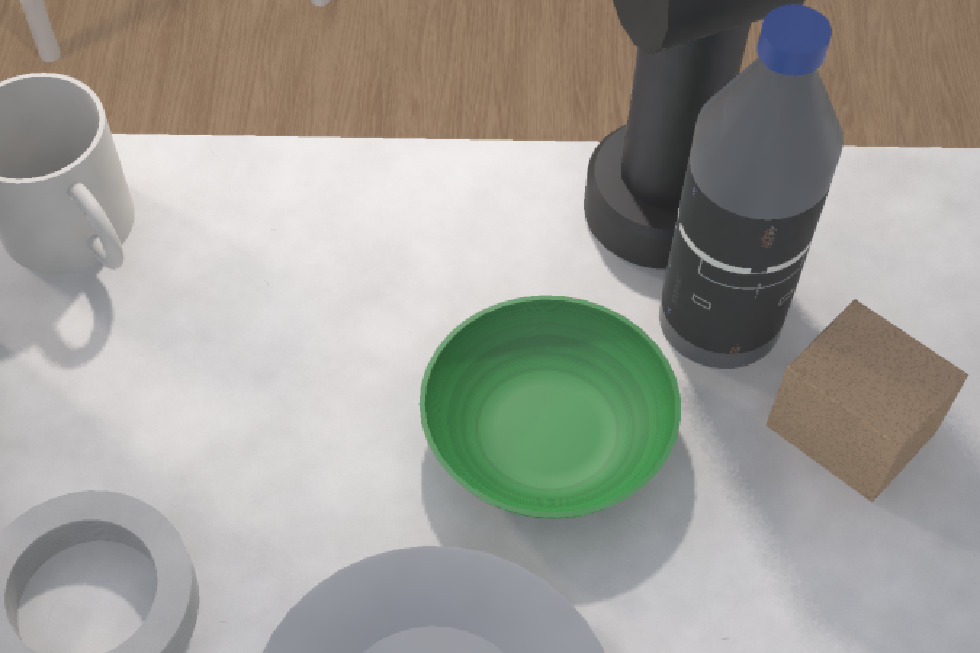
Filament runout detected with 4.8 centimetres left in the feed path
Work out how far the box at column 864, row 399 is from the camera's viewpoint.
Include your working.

Actual size ≈ 7.8 cm
Opposite edges: (801, 352), (925, 442)
Apparent size = √((925 − 801)² + (442 − 352)²) = 153 px
Focal length ≈ 1410 px
Depth = focal length × actual size ÷ apparent size = 1410 × 7.8 ÷ 153 = 71.9 cm
